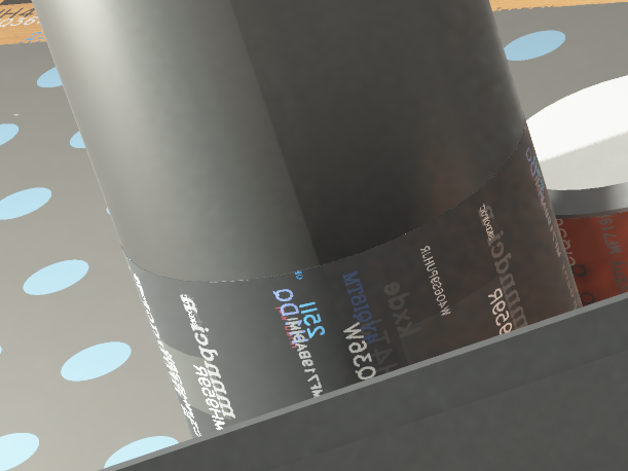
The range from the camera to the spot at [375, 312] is 0.62 metres.
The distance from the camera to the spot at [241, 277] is 0.62 metres.
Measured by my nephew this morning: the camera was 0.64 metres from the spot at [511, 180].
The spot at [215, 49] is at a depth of 0.6 metres.
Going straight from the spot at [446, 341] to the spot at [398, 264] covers 0.02 metres.
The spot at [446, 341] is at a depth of 0.63 metres.
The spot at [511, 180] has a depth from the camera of 0.64 metres.
